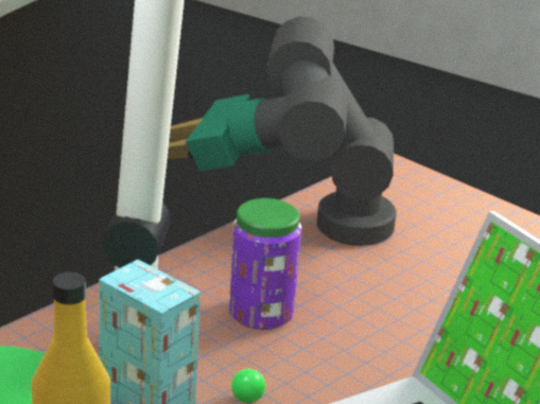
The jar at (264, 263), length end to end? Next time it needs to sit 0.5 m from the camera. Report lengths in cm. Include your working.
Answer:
Depth ≈ 170.5 cm
Edge pixels: (260, 329), (269, 199)
Size in the image = √((269 − 260)² + (329 − 199)²) = 130 px
Focal length ≈ 1370 px
Real size = depth × size in the image ÷ focal length = 170.5 × 130 ÷ 1370 = 16.2 cm
